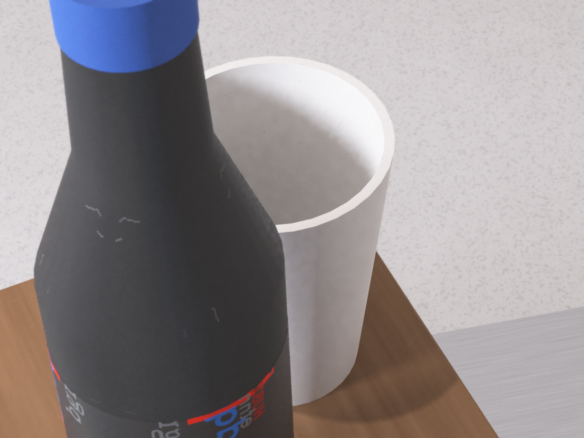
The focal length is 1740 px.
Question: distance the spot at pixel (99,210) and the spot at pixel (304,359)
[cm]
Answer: 16.7

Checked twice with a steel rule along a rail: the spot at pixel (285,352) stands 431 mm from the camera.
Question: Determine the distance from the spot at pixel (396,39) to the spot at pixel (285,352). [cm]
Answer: 142.5

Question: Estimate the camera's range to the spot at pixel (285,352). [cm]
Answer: 43.1

